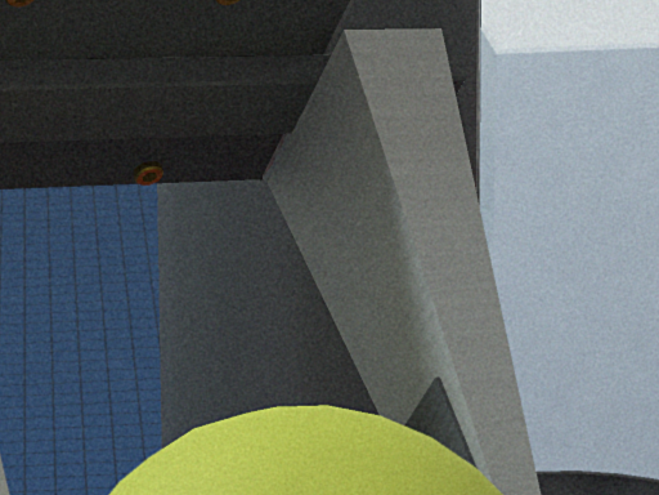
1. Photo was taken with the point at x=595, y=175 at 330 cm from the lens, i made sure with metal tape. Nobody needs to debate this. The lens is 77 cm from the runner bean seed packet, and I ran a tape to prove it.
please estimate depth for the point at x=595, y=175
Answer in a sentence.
The depth of the point at x=595, y=175 is 330 cm.
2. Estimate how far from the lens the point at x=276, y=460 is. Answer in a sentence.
In camera coordinates, the point at x=276, y=460 has a depth of 40 cm.
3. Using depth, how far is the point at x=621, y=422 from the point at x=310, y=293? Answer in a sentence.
Going straight from the point at x=621, y=422 to the point at x=310, y=293 covers 269.9 cm.
